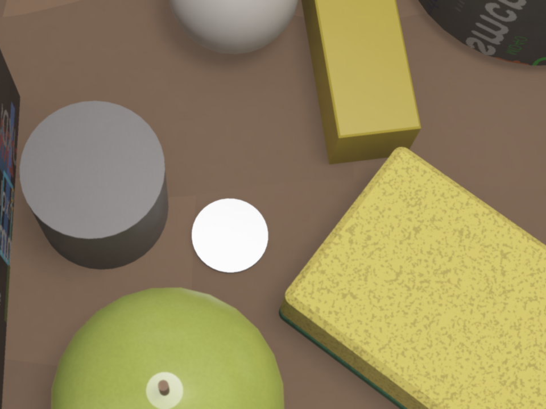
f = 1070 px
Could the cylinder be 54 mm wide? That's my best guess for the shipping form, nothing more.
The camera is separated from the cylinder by 289 mm.
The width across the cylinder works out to 39 mm.
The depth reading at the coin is 320 mm.
